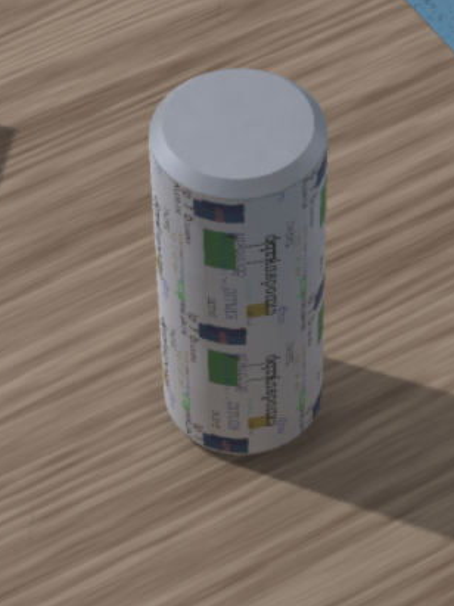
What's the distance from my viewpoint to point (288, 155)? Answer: 28 in.
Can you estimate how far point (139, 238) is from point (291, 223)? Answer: Just about 6 in.
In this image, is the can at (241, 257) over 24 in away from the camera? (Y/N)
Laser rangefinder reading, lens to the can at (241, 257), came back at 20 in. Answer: N.
